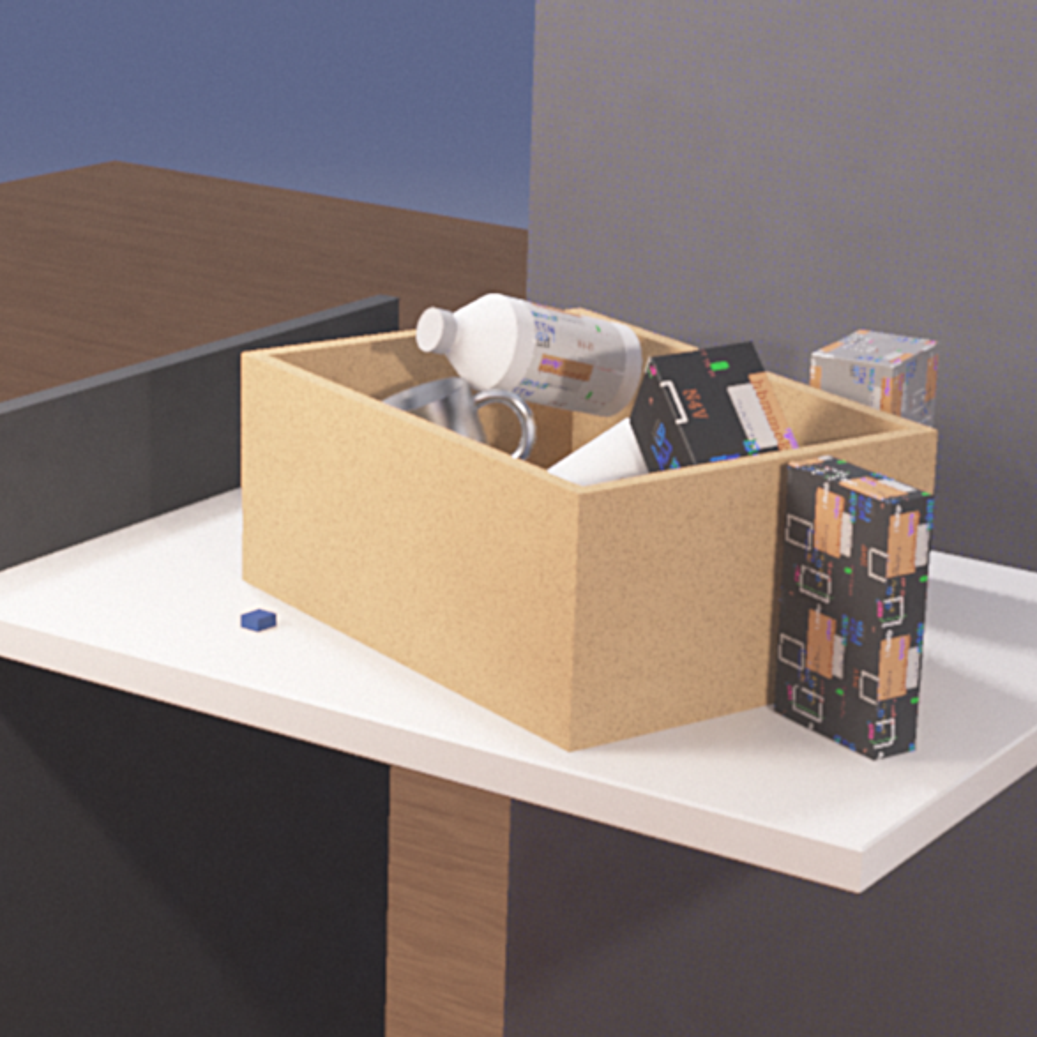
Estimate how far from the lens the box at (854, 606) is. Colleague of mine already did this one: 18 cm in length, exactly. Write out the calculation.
Real span = 18.0 cm (as stated)
Endpoints: (842, 746), (862, 469)
Apparent span = sqrt((862 - 842)^2 + (746 - 469)^2) = 278 px
Focal length: about 3020 px
Distance from the camera = focal length * real span / apparent span = 3020 * 18.0 / 278 = 195.5 cm
